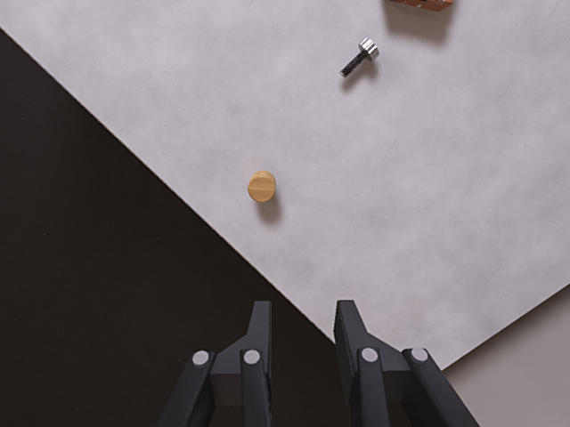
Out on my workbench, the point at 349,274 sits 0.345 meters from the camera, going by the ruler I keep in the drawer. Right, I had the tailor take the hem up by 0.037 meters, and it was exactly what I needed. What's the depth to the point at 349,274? 0.345 meters
